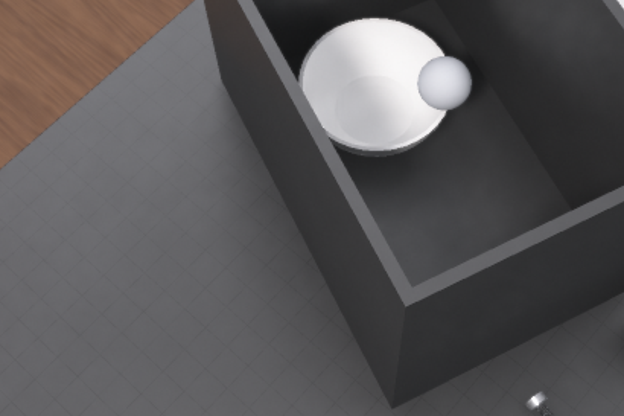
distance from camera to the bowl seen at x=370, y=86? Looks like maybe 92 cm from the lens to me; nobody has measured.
About 83.1 cm.
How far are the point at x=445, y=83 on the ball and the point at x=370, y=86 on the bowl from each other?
About 10.3 cm.
